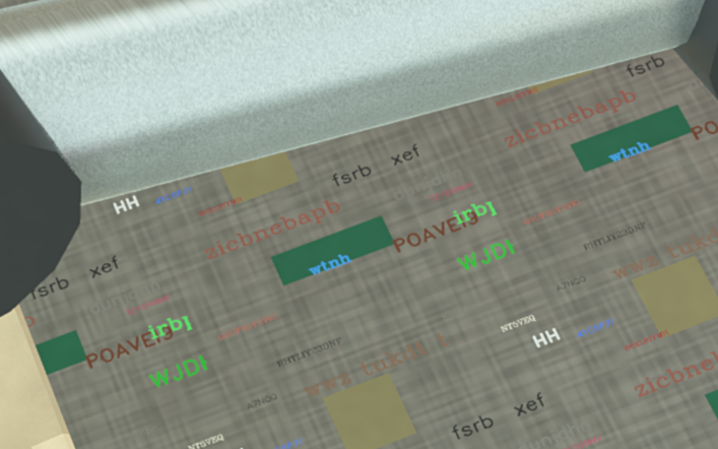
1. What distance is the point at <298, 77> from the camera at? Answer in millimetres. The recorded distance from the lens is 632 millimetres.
632 mm
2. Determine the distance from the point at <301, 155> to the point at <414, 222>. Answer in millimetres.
Approximately 91 mm
